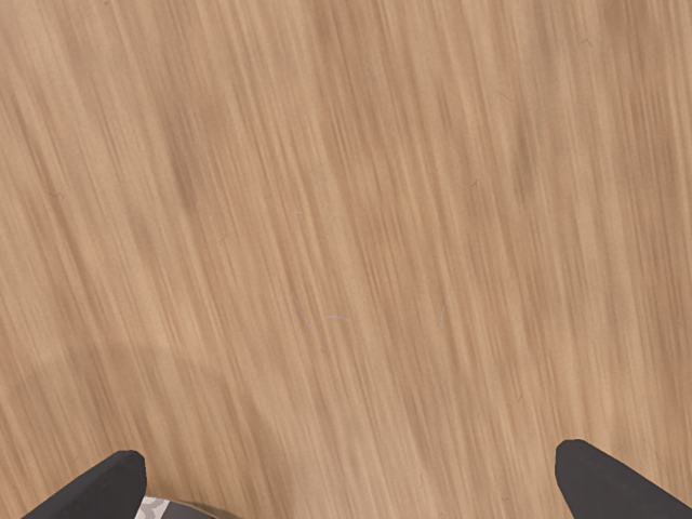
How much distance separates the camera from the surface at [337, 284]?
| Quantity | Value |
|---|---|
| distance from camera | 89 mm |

89 mm.

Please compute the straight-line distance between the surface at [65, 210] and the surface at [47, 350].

27 mm.

